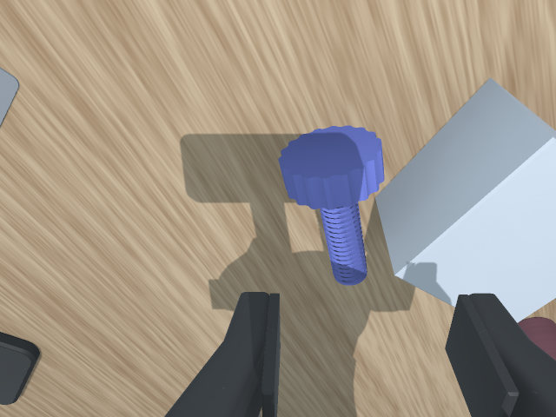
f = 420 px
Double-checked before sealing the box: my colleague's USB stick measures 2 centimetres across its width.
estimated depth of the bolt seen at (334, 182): 14 centimetres
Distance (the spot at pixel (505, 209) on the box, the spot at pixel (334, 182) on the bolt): 5 centimetres
